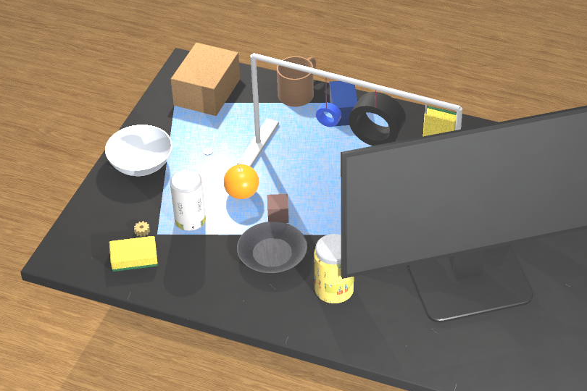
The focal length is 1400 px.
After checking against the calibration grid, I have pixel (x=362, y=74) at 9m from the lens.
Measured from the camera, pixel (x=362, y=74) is 9m away.
